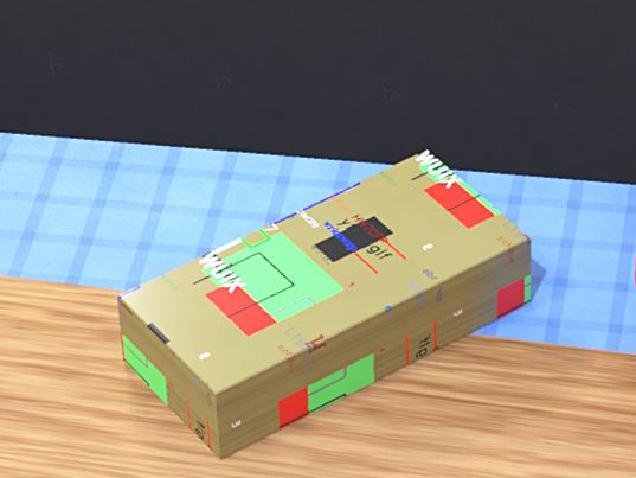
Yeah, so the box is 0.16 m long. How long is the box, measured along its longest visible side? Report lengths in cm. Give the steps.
Actual size ~ 16.0 cm (from the question)
There's nothing to calculate: the length is 16.0 cm.
